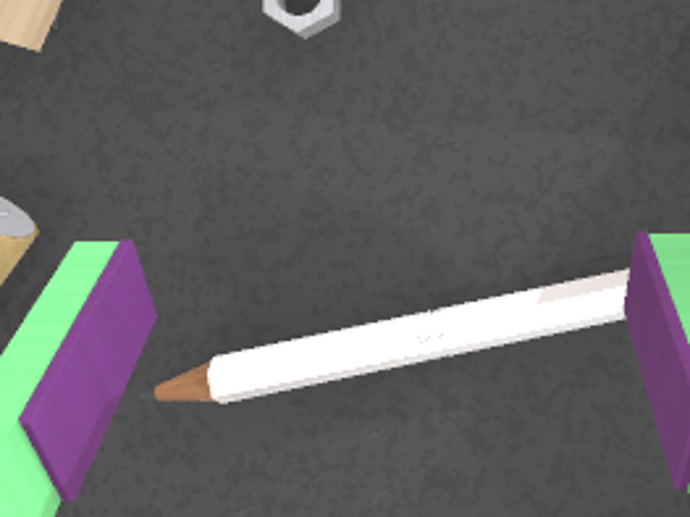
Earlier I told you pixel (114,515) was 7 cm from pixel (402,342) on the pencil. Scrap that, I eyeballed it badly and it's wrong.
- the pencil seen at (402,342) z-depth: 13.2 cm
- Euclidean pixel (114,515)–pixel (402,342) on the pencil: 6.6 cm
